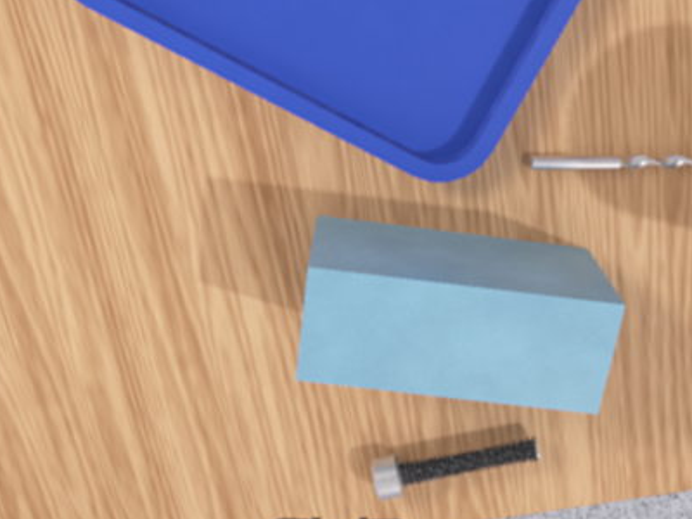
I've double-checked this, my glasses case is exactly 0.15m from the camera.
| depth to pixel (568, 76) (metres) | 0.36 |
